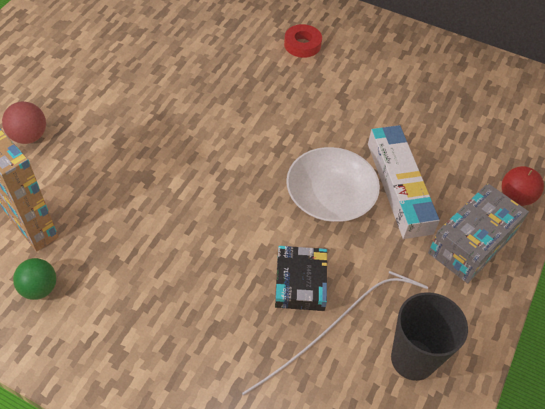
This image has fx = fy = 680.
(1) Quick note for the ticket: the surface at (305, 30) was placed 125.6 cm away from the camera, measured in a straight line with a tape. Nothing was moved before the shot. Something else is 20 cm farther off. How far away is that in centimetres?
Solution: 145.6 cm.
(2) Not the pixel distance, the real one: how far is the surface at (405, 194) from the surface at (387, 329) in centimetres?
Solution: 20.9 cm.
